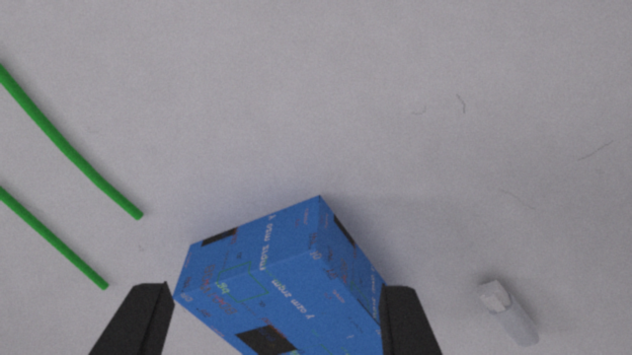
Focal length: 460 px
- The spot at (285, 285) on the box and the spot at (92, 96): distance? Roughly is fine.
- 11cm.
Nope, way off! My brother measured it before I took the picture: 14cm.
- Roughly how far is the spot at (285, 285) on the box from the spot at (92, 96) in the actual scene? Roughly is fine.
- 14cm.
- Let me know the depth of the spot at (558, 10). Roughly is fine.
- 19cm.
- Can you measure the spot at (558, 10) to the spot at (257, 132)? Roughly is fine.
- 15cm.
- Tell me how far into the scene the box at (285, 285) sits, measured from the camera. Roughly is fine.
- 25cm.
